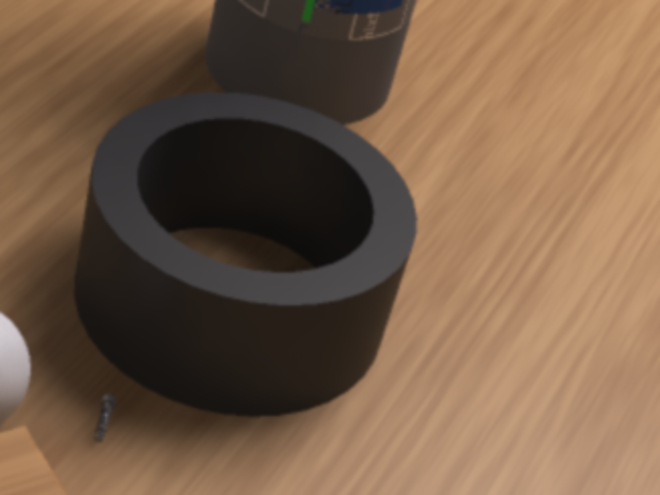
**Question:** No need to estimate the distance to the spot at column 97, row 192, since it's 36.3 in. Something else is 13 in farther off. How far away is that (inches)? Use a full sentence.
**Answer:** Going by the figure you gave, it's 49.3 in.

